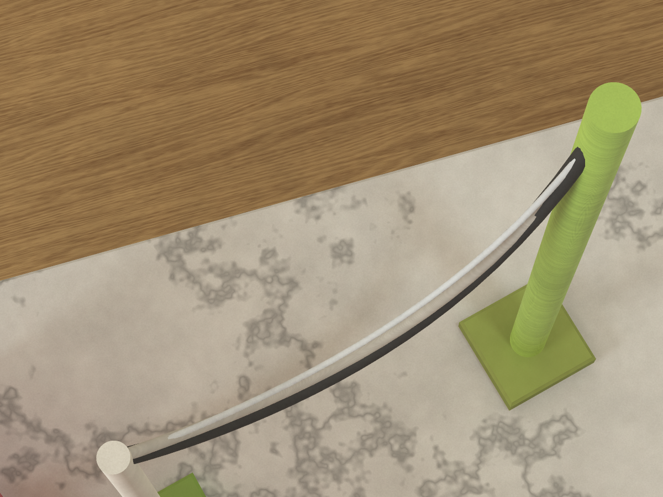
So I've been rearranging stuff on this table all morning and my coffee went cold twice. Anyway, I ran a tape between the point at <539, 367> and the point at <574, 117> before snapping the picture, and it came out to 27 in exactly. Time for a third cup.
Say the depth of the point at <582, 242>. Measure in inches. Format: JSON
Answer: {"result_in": 27.3}
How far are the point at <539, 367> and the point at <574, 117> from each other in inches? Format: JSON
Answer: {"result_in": 27}
